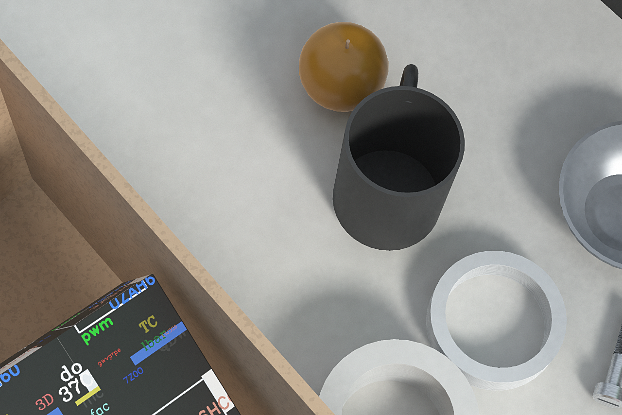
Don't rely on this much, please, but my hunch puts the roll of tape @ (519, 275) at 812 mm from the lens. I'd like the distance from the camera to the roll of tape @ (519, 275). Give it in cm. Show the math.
Physical span ≈ 9.7 cm
Opposite edges: (447, 270), (547, 366)
Apparent span = √((547 − 447)² + (366 − 270)²) = 139 px
Focal length ≈ 1370 px
Depth = focal length × physical span / apparent span = 1370 × 9.7 / 139 = 95.6 cm
